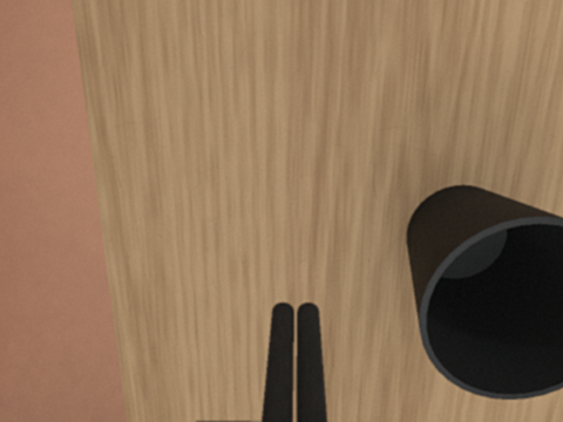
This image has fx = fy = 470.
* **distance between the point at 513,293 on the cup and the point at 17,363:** 12.9 inches
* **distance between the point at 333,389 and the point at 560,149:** 8.4 inches
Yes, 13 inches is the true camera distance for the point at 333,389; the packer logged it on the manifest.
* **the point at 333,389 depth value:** 13 inches
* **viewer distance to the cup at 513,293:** 10.4 inches
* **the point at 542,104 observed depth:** 10.3 inches
